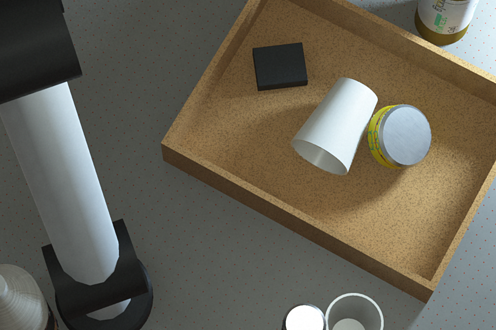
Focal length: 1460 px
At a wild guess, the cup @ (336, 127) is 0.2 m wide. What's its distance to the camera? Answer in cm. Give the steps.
Real size ≈ 7.2 cm
Opposite edges: (313, 112), (362, 136)
Apparent size = √((362 − 313)² + (136 − 112)²) = 55 px
Distance = focal length × real size ÷ apparent size = 1460 × 7.2 ÷ 55 = 191.1 cm
